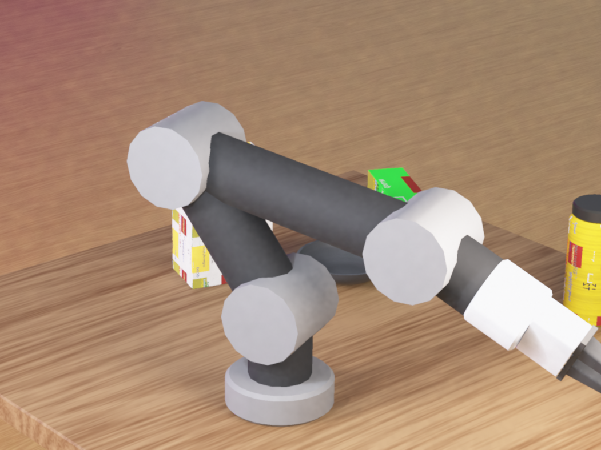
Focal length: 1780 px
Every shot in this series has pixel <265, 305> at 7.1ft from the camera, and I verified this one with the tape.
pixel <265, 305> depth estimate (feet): 7.1
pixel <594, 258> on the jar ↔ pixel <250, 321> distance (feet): 1.8
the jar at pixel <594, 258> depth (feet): 8
